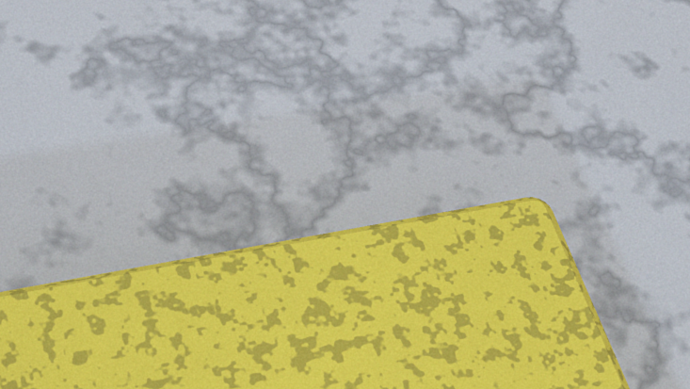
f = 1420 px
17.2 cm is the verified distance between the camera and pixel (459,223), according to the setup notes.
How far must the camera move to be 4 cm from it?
That comes to 13.2 cm.
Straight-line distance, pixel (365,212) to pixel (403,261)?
2.7 cm
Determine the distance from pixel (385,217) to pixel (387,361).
Straight line: 3.7 cm.
